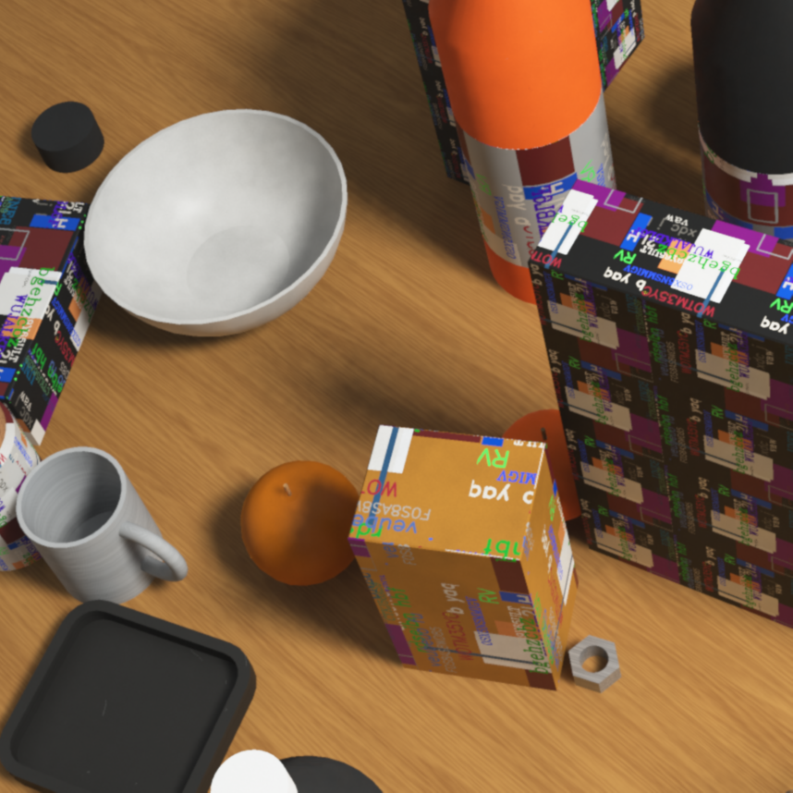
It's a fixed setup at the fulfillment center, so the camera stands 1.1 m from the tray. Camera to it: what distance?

1.1 m

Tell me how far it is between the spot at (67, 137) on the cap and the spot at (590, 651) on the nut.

0.57 m

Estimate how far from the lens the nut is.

1.051 m

